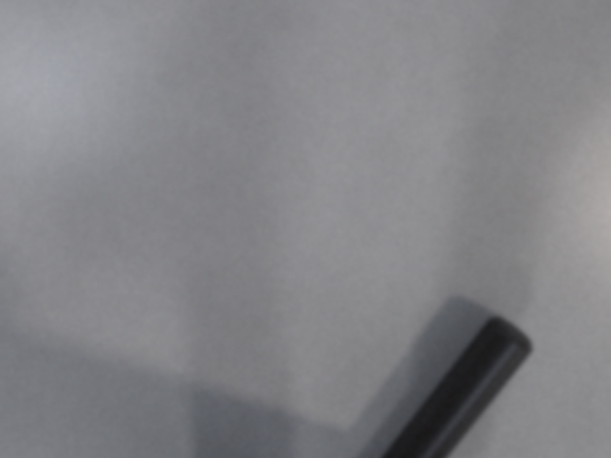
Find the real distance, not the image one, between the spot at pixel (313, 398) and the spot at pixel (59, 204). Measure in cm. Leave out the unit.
4.1
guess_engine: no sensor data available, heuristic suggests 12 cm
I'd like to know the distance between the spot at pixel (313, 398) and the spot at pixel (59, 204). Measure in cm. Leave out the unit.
4.1
